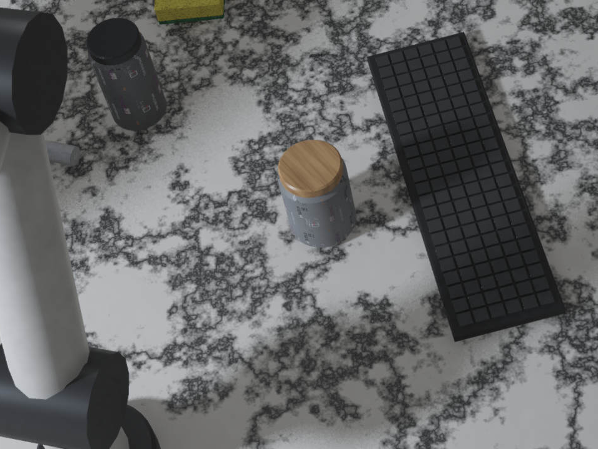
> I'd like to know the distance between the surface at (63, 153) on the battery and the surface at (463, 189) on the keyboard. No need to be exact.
It comes to 0.5 m.
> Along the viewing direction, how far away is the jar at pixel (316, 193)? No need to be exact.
Its depth is about 1.7 m.
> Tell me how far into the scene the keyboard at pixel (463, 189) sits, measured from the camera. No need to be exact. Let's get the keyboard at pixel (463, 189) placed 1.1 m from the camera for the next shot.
Somewhere near 1.8 m.
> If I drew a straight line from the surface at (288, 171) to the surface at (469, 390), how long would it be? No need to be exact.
0.3 m or so.
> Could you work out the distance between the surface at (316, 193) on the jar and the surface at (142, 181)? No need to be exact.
I'd say 0.3 m.
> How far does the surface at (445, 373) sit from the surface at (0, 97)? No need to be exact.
That's roughly 0.7 m.
